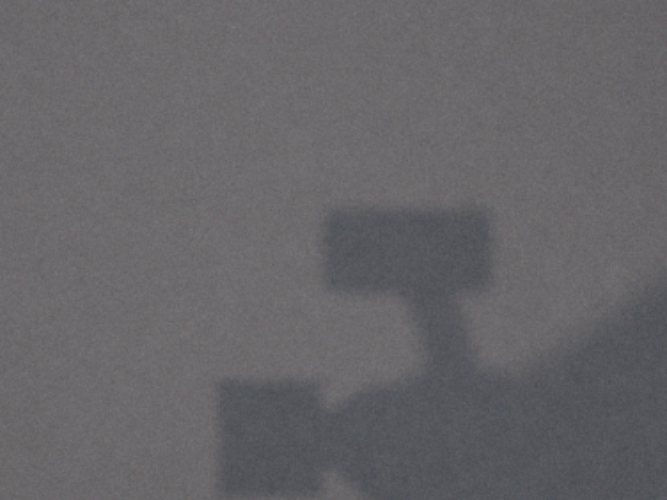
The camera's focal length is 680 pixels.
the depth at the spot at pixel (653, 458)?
9.7 inches.
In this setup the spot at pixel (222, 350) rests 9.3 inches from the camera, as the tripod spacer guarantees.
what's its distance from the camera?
9.3 inches.
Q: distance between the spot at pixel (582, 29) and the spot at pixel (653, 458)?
Straight line: 6 inches.
